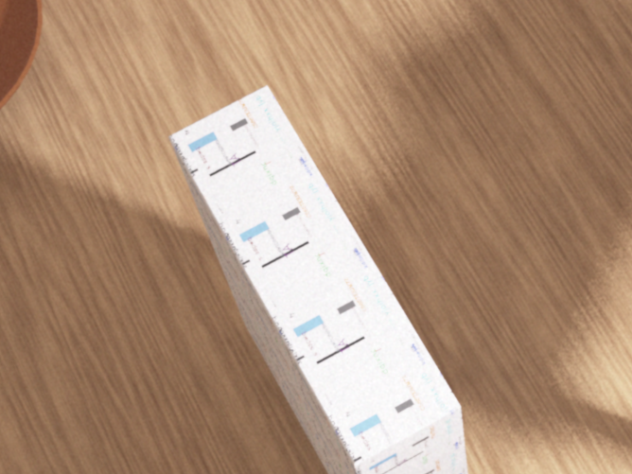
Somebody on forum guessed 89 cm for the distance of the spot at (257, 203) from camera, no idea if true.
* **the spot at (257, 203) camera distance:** 85.8 cm
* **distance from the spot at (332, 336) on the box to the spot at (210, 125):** 12.7 cm
